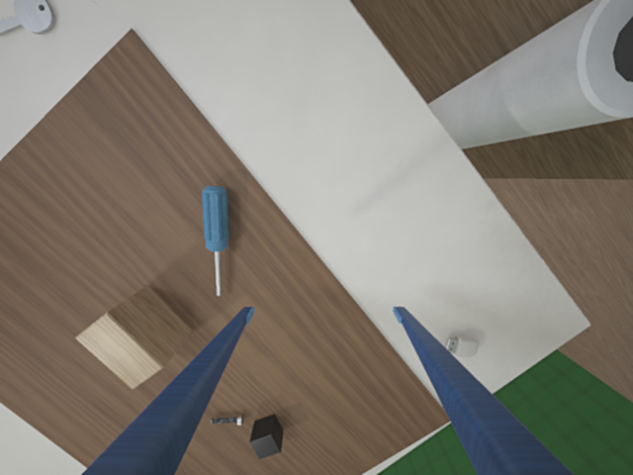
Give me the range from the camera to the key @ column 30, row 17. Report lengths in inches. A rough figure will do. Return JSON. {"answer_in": 7}
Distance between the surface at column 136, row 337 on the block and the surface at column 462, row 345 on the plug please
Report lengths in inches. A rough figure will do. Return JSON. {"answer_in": 11}
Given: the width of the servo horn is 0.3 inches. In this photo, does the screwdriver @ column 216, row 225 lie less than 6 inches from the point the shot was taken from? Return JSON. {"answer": false}
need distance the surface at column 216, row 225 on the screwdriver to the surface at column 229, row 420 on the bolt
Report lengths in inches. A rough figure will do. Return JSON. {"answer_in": 8}
